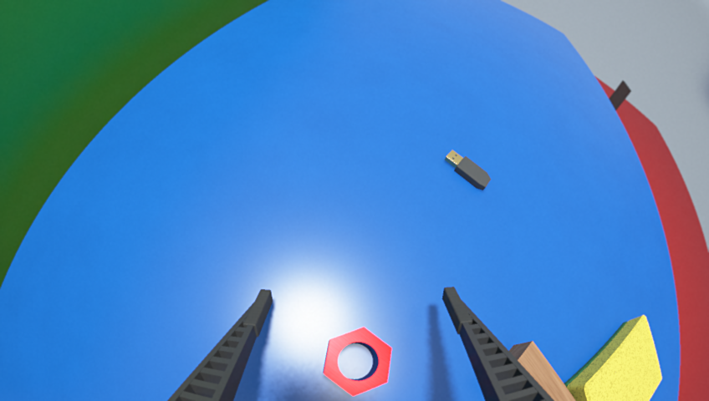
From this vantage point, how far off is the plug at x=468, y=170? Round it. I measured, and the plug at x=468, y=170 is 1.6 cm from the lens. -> I think there's been a mix-up: it looks like 22 cm, not 1.6 cm.
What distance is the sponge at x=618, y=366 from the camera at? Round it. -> 12 cm
